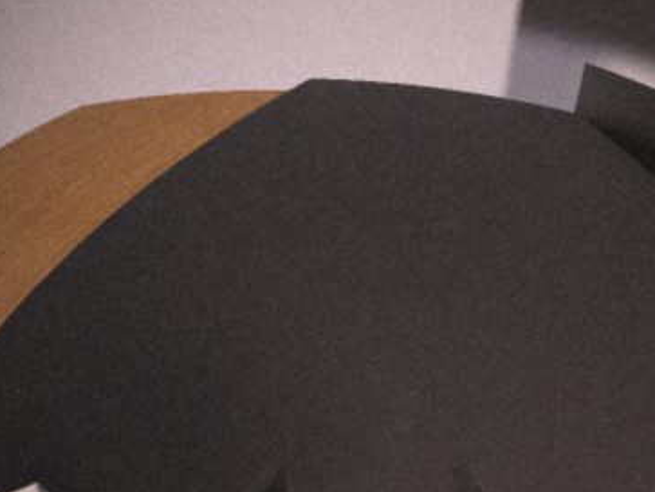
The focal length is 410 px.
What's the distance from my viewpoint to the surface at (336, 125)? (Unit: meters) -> It's roughly 0.786 m from the lens.
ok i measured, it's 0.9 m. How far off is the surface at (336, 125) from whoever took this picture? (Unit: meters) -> 0.9 m, going by the figure you gave.
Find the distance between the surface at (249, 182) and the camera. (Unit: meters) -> The depth is 0.621 m.
